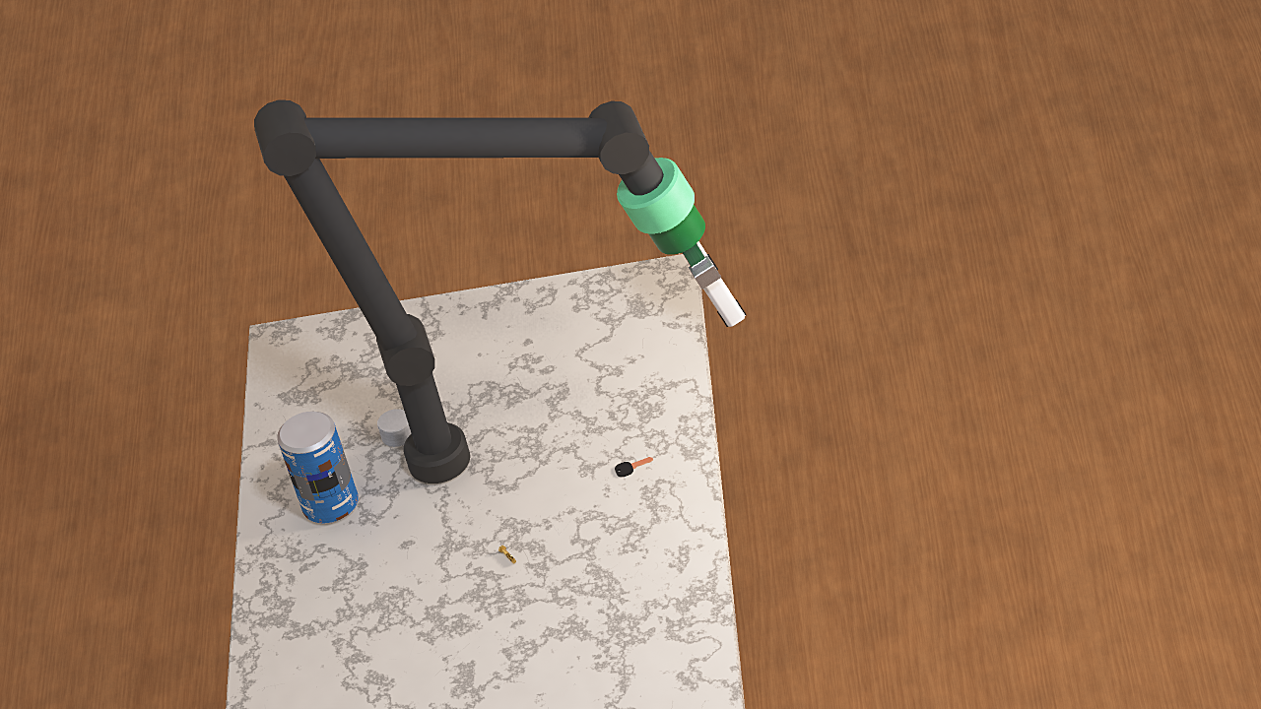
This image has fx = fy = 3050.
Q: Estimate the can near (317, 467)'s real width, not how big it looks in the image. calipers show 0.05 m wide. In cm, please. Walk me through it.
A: Physical size: about 5.0 cm (from the question)
So the width is 5.0 cm.
